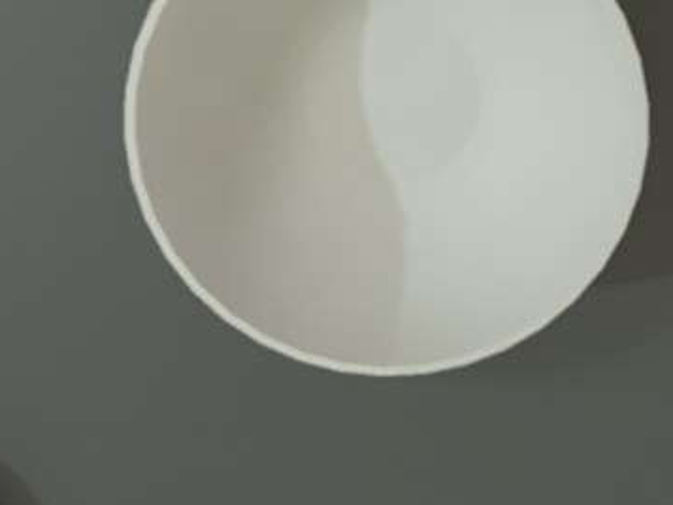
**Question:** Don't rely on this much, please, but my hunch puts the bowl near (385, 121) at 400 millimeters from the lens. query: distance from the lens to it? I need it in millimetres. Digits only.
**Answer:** 399

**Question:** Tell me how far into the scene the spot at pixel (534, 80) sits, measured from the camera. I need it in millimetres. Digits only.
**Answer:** 380

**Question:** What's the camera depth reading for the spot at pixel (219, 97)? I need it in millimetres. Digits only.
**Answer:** 384

